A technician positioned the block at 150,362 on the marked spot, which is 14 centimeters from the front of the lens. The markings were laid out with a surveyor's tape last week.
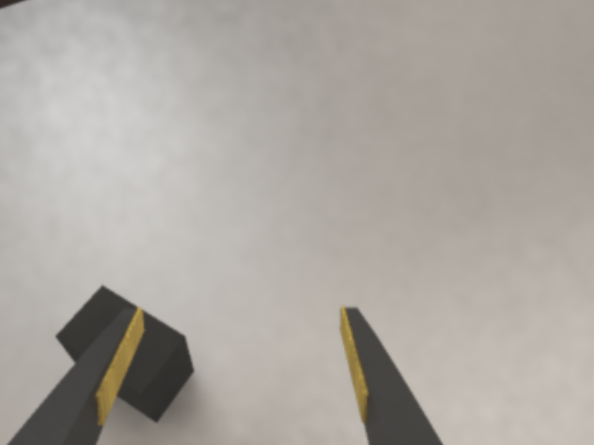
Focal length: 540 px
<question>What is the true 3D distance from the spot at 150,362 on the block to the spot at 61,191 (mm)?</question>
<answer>96</answer>
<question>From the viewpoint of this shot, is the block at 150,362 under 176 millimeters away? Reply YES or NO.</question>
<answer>YES.</answer>
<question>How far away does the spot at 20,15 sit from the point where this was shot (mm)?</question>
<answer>265</answer>
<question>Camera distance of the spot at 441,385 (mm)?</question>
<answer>170</answer>
